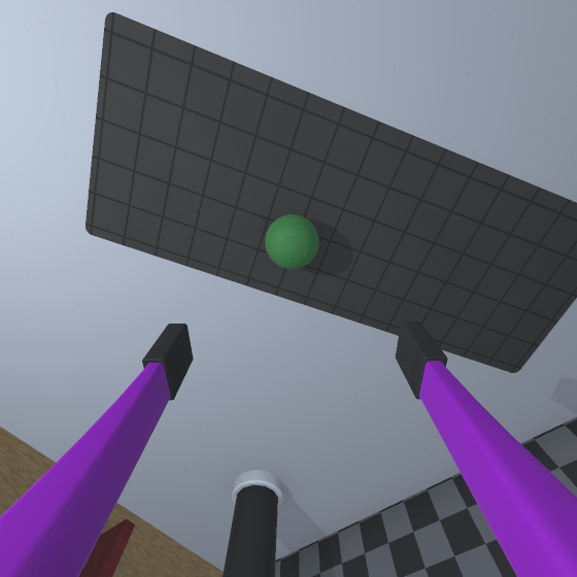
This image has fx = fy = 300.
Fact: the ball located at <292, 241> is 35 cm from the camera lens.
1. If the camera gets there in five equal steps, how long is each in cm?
7 cm.
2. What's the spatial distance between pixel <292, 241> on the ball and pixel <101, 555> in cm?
Around 293.5 cm.
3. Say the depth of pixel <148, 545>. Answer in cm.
Around 240.5 cm.
